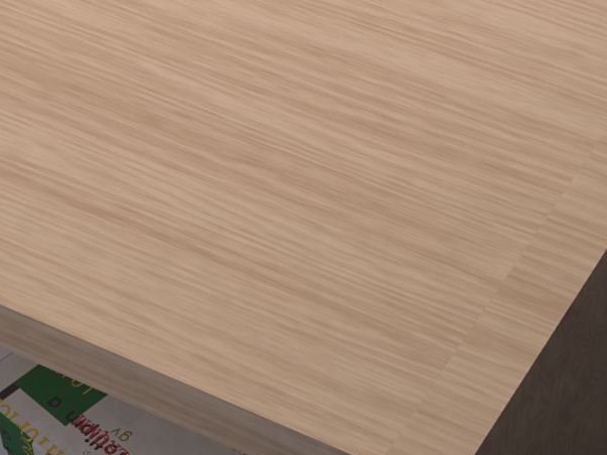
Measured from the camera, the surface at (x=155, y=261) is 18.7 inches away.
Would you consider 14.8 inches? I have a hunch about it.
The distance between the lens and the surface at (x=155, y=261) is 18.7 inches.
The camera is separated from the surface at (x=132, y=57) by 20.7 inches.
